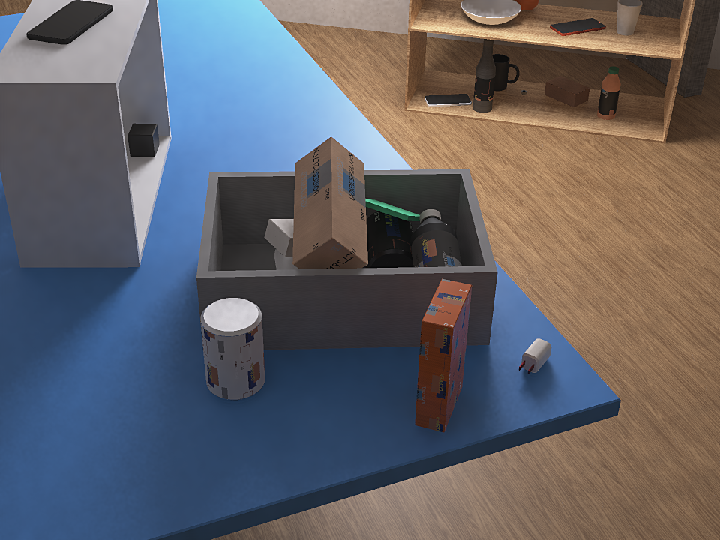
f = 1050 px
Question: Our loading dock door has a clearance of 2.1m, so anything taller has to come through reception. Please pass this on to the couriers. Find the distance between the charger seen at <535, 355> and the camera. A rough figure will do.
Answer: The z-distance from the camera to the charger seen at <535, 355> is 1.3m.

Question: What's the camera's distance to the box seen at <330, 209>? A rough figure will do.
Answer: The distance between the lens and the box seen at <330, 209> is 1.3m.

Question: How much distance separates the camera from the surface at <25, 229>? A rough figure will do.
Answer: Along the camera's viewing axis, the surface at <25, 229> is 1.5m out.

